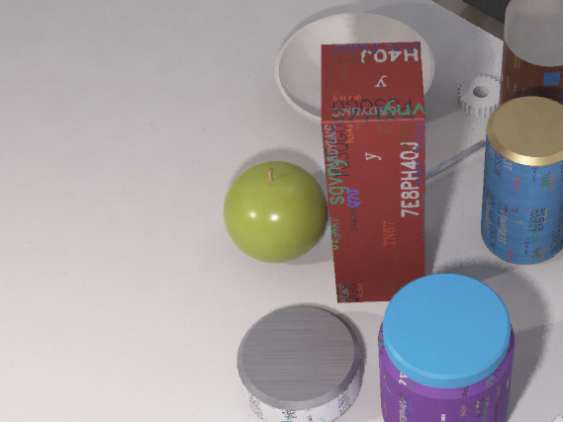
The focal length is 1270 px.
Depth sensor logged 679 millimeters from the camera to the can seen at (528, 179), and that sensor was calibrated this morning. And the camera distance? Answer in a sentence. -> The depth of the can seen at (528, 179) is 679 millimeters.
